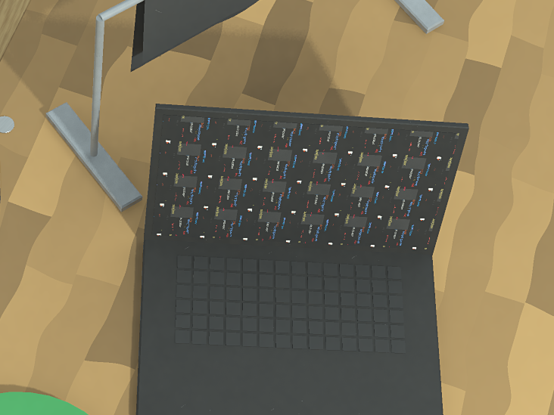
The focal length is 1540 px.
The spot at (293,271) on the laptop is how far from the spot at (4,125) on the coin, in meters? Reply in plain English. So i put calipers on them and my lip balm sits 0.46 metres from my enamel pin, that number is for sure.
As the crow flies, the spot at (4,125) on the coin to the spot at (293,271) on the laptop is 0.39 metres.
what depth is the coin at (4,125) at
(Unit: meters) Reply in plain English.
The z-distance from the camera to the coin at (4,125) is 1.86 metres.
